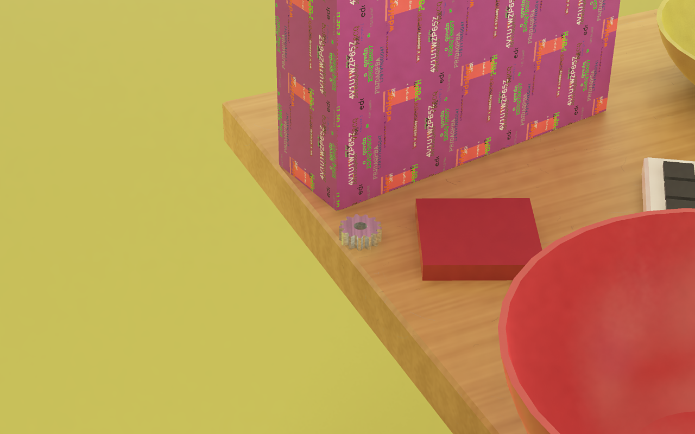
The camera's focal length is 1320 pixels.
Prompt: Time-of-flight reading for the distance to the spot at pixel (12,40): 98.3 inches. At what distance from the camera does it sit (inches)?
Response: Using the given value, 98.3 inches.

